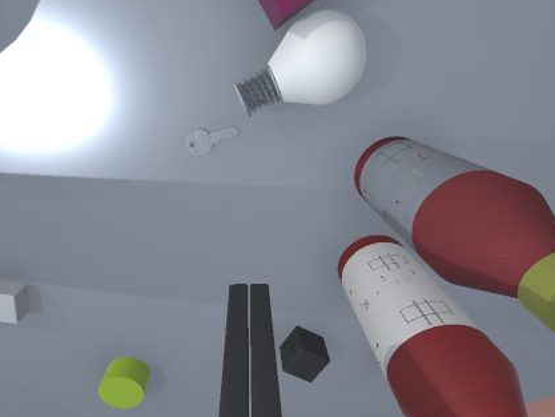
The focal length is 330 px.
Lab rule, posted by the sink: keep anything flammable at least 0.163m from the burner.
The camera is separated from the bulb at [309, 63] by 0.198m.
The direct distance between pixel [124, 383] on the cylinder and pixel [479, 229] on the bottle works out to 0.339m.
